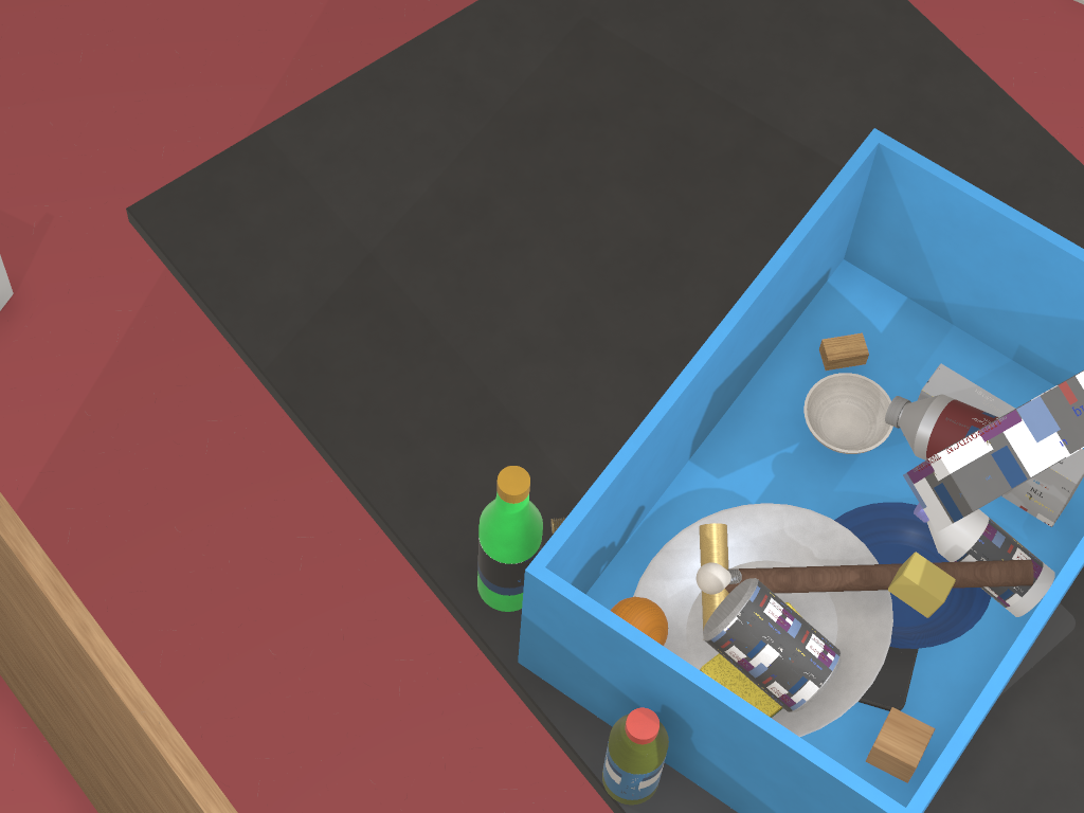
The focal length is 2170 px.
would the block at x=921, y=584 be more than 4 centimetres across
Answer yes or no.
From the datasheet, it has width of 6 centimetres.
yes

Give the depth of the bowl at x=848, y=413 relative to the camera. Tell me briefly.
That's 261 centimetres.

